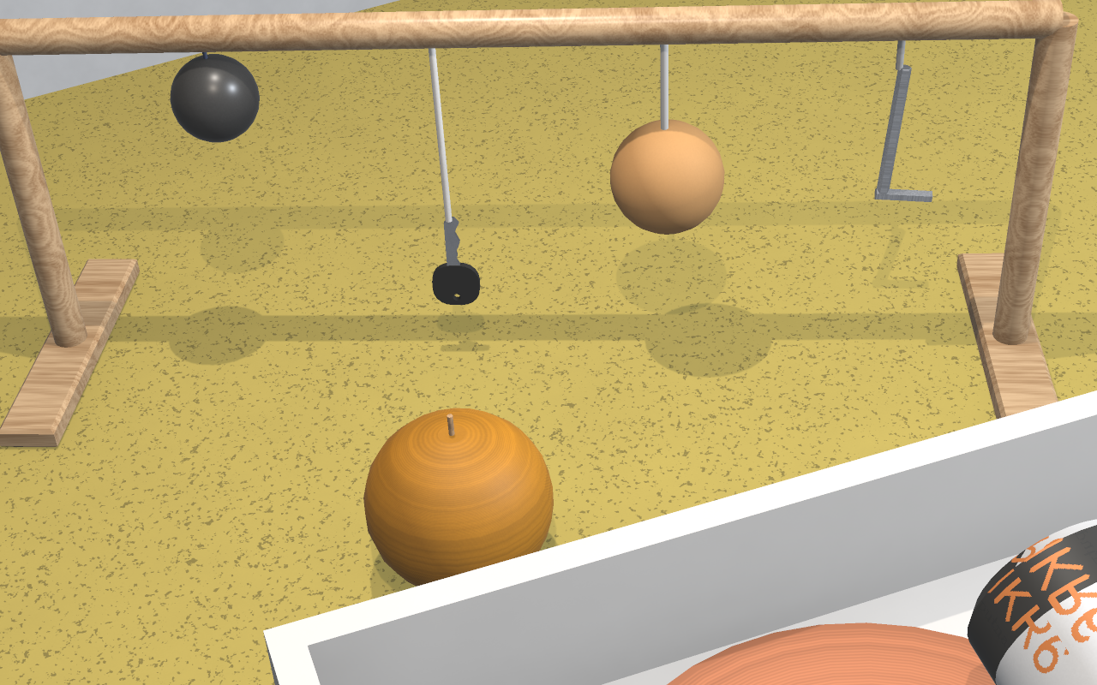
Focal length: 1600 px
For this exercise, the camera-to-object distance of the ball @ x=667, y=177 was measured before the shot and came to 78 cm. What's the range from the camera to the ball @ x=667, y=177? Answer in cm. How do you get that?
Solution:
Depth ≈ 78.0 cm (as stated)
No estimate is needed, so the answer is 78.0 cm.
